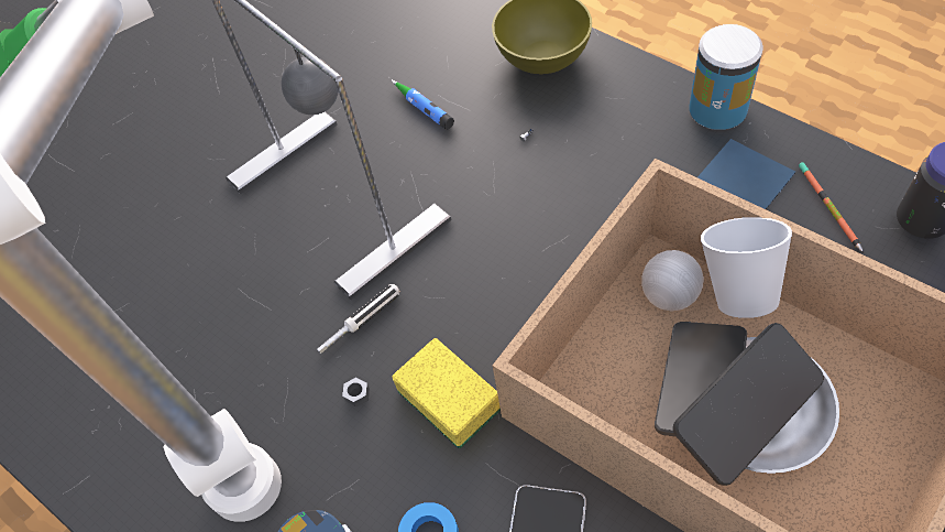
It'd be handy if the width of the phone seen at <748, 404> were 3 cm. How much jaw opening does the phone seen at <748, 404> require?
Approximately 7.7 cm.

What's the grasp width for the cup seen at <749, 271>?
Approximately 7.1 cm.

